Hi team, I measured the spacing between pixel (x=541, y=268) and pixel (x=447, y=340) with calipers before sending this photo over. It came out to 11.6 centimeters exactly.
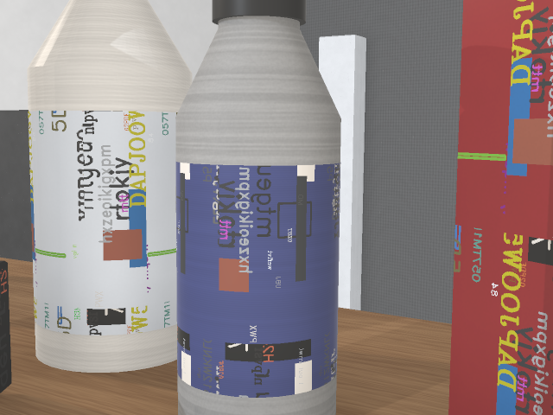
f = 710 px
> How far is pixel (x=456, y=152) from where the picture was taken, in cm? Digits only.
228.6
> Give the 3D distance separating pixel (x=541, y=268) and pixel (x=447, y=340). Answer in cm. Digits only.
11.6
